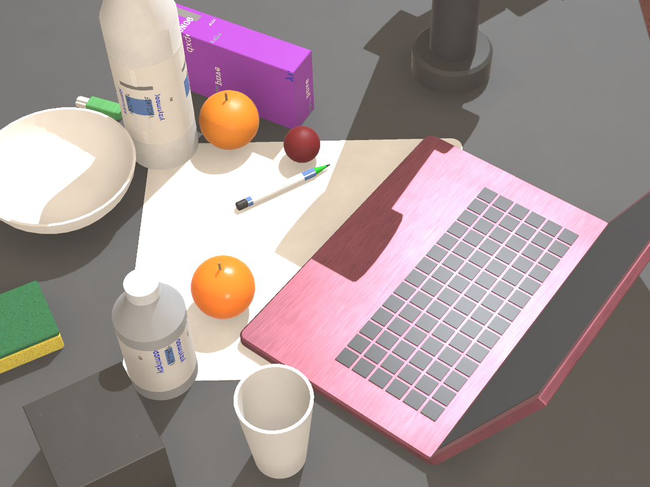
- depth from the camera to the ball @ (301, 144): 115 centimetres
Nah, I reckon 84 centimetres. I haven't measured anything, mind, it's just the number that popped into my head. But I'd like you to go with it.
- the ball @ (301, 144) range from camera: 115 centimetres
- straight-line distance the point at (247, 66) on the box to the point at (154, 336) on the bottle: 37 centimetres
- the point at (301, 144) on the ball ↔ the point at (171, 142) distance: 14 centimetres
